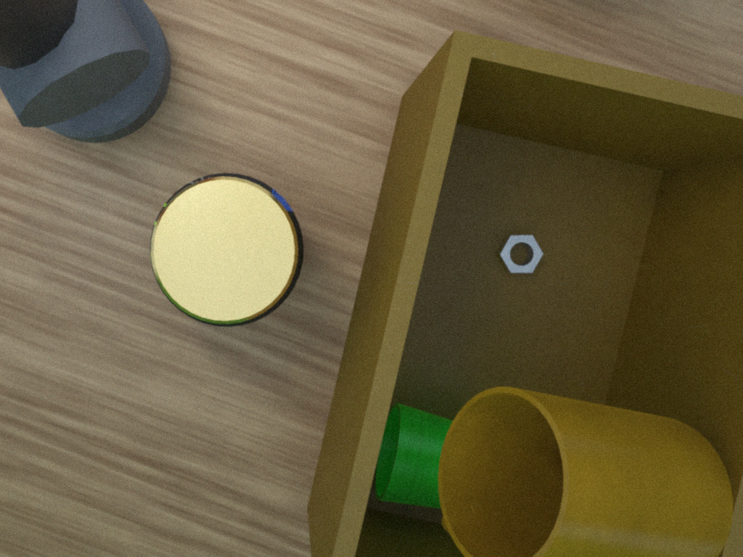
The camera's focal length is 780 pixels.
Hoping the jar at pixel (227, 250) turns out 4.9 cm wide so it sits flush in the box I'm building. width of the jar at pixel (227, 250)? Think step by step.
Distance from the camera ≈ 42.9 cm
Edges: (159, 283), (294, 216)
Size in pixels = √((294 - 159)² + (283 - 216)²) = 151 px
Physical size = distance from the camera × size in pixels / focal length = 42.9 × 151 / 780 = 8.3 cm
